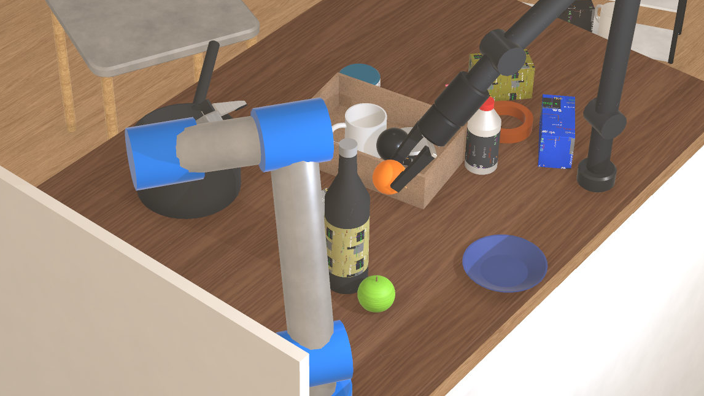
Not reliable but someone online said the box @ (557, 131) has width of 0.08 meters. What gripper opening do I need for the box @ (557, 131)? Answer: 0.07 meters.
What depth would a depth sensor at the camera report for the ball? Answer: 2.87 meters.
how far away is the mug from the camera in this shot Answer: 3 meters.
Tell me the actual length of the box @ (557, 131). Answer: 0.15 meters.
